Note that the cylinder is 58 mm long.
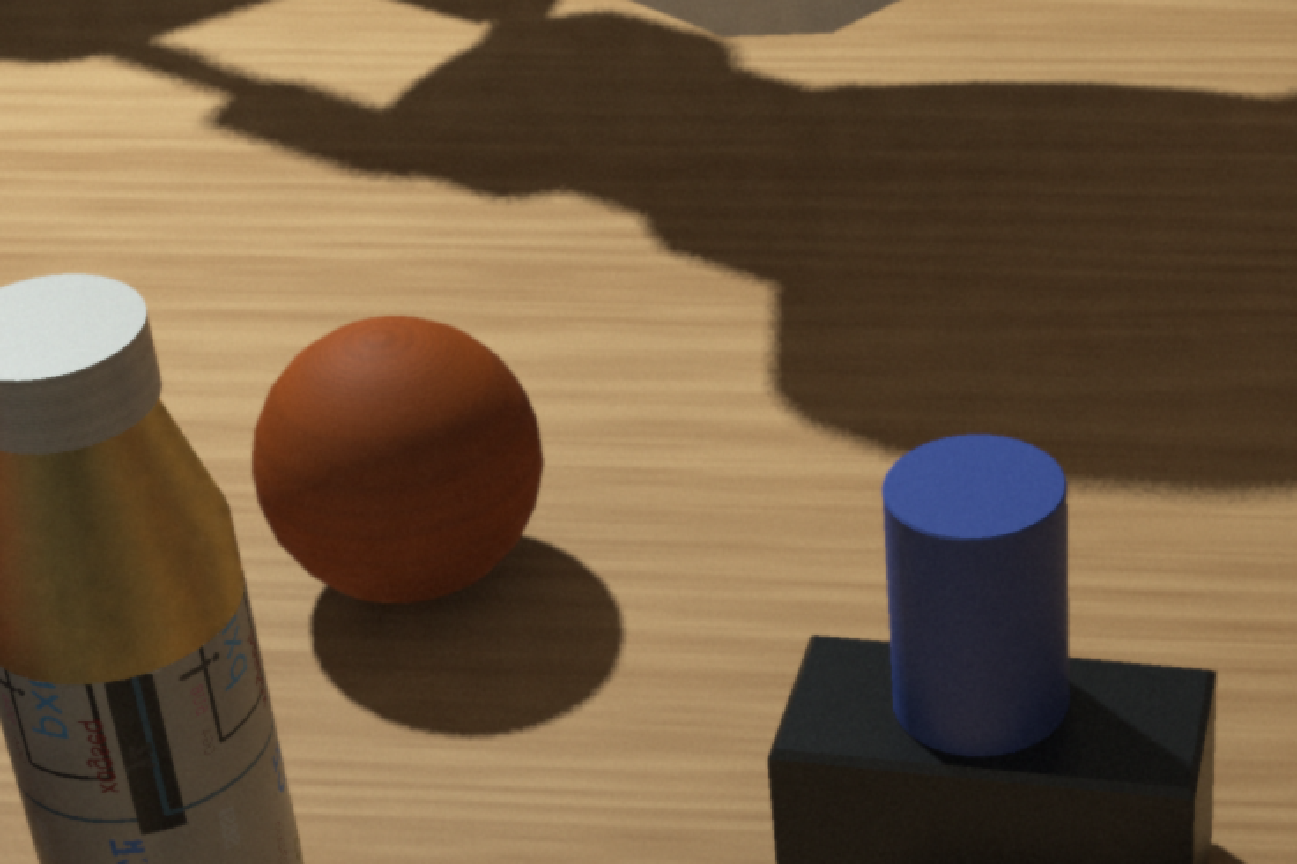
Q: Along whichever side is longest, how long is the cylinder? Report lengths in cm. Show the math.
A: Actual span = 5.8 cm (as stated)
There's nothing to calculate: the length is 5.8 cm.
